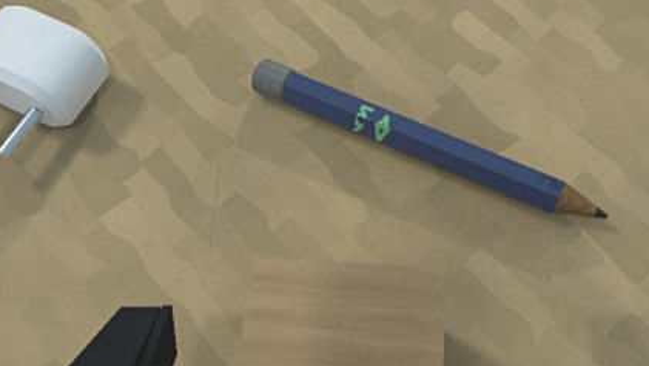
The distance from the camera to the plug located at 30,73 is 9 inches.
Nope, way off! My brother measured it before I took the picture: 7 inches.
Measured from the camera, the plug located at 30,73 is 7 inches away.
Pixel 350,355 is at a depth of 5 inches.
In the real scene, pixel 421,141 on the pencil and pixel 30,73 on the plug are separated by 3 inches, point to point.
